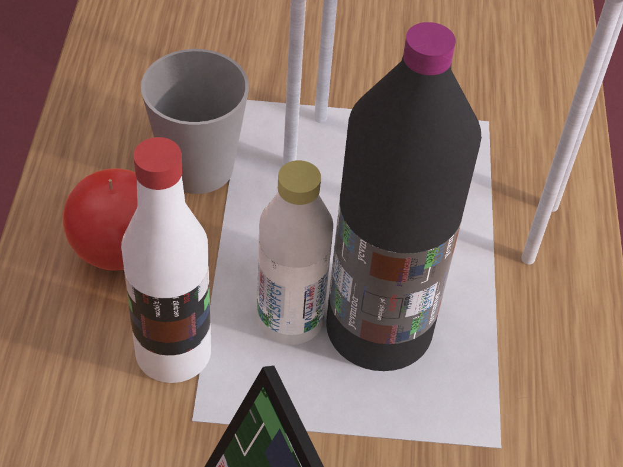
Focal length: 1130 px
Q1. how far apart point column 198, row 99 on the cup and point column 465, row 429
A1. Just about 37.1 cm.

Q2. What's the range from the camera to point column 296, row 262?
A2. Around 81.8 cm.

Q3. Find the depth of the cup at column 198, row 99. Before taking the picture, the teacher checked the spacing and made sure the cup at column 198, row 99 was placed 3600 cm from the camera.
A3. Roughly 99.8 cm. The 3600 cm figure must have the wrong number or unit.

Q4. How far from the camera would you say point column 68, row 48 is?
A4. 110.5 cm from the camera.

